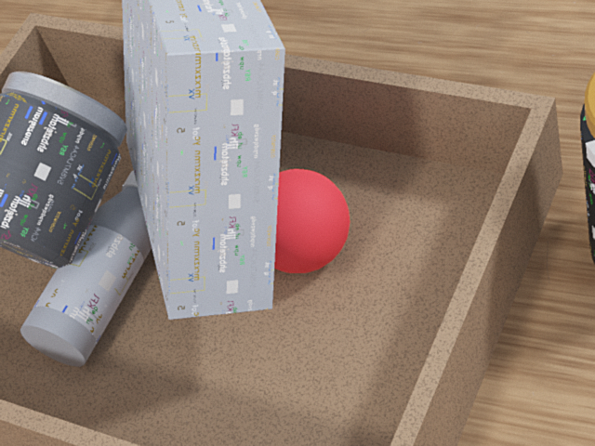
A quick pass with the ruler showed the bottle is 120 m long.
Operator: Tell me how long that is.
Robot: 120 m can't be right. It looks like about 119 mm.
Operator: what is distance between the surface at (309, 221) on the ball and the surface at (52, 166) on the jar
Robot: 159 mm
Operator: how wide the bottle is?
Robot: 40 mm
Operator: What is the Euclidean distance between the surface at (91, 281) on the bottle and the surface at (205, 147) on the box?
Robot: 181 mm
